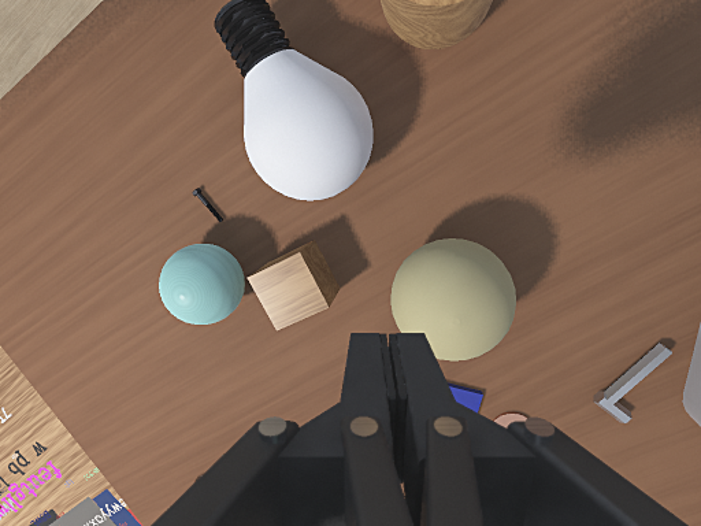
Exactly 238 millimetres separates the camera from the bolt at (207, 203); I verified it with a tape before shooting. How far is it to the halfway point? It works out to 119 millimetres.
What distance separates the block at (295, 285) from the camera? The distance from the camera to the block at (295, 285) is 213 millimetres.
